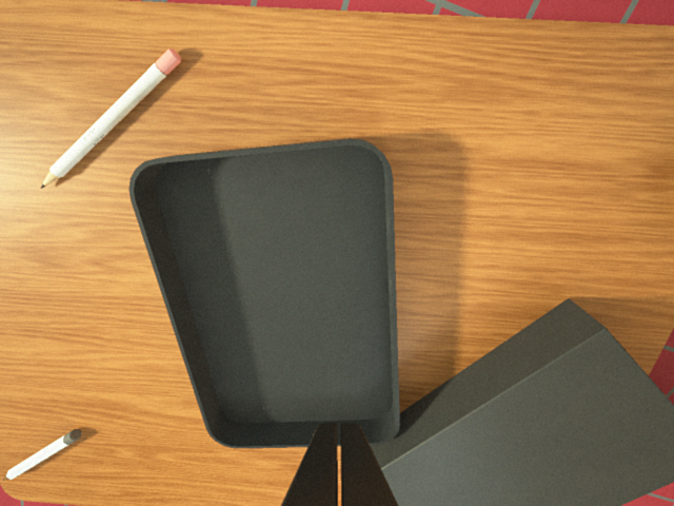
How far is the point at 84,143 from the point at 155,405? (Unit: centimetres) Roughly 21.4 centimetres
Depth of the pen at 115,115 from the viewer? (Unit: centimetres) Roughly 18.3 centimetres
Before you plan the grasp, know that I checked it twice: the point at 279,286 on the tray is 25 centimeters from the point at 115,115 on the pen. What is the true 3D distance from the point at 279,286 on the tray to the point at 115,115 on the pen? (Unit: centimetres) 25 centimetres
